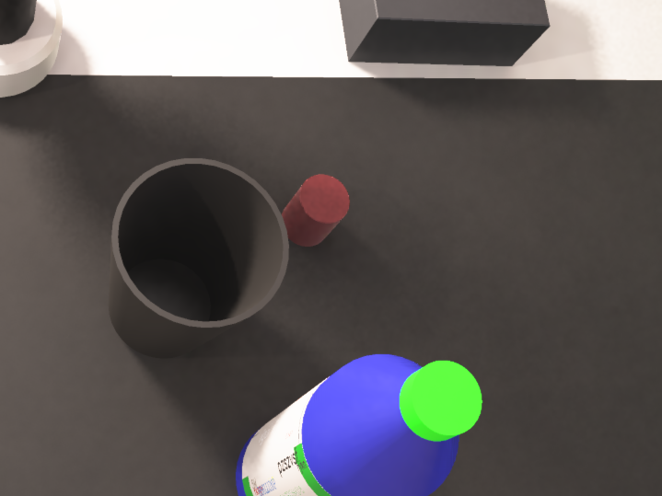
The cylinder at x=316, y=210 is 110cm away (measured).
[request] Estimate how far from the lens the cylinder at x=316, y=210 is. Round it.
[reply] 110cm
